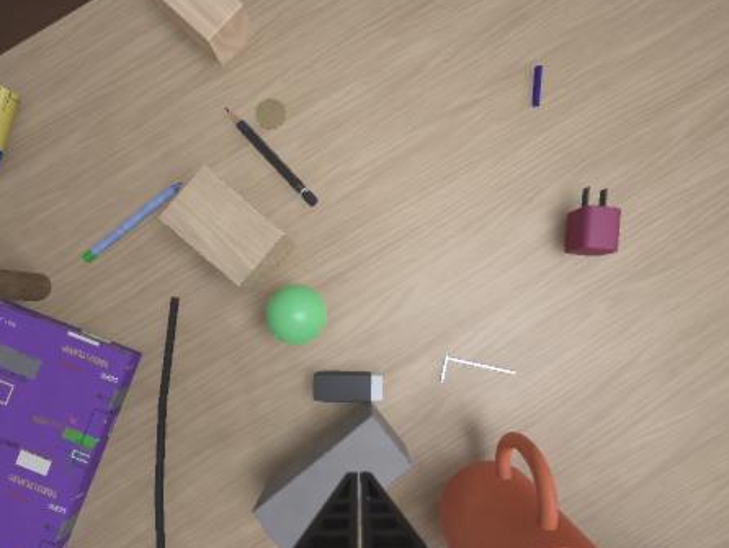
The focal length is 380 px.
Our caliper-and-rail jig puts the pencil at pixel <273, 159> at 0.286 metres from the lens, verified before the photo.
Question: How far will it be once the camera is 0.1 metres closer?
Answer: 0.186 metres

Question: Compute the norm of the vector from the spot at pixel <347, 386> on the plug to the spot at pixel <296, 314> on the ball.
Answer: 0.068 metres

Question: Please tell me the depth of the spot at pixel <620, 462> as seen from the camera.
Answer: 0.278 metres

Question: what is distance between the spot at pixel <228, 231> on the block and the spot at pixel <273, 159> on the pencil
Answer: 0.079 metres

